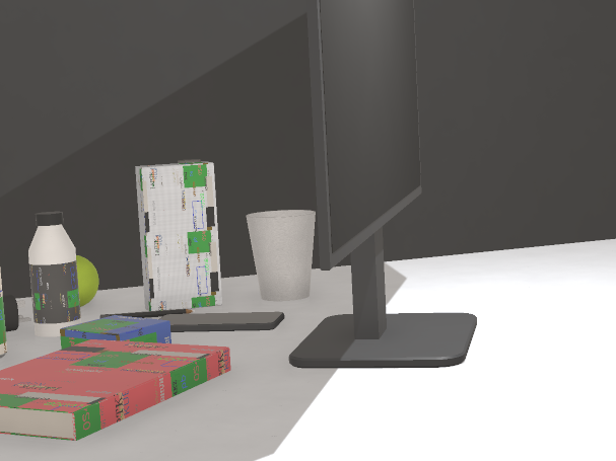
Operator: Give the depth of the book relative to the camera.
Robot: Approx. 100.5 cm.
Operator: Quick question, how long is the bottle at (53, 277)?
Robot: Approx. 14 cm.
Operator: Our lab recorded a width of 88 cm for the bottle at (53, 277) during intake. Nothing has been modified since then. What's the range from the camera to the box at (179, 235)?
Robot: Approx. 146.1 cm.
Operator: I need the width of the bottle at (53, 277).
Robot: That 88 cm doesn't fit this picture. I'd estimate 5 cm.
